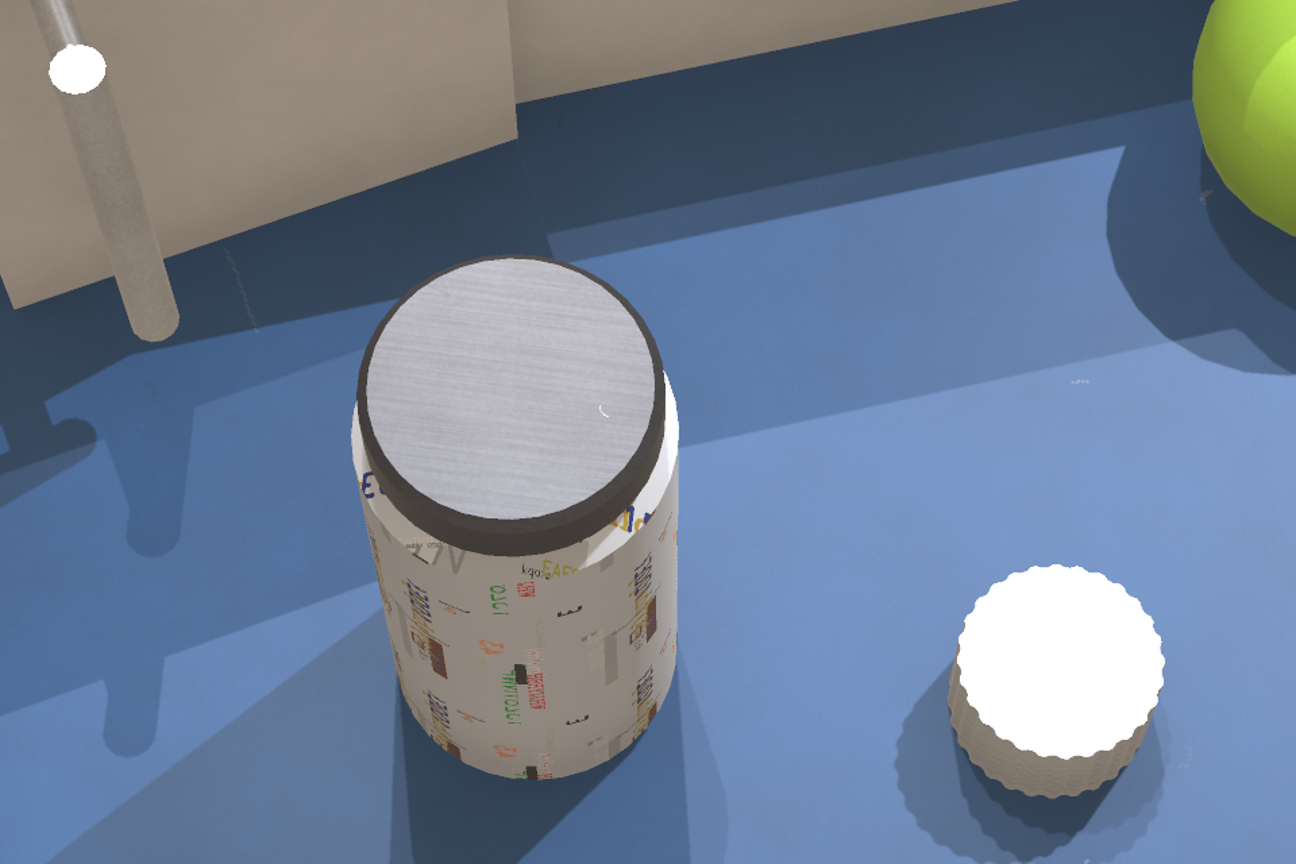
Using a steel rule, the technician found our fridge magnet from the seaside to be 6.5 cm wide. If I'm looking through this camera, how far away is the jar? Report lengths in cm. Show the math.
Real size ≈ 6.1 cm
Endpoints: (365, 517), (677, 517)
Size in the image = 677 − 365 = 312 px
Focal length ≈ 3370 px
Distance from the camera = focal length × real size / size in the image = 3370 × 6.1 / 312 = 65.9 cm
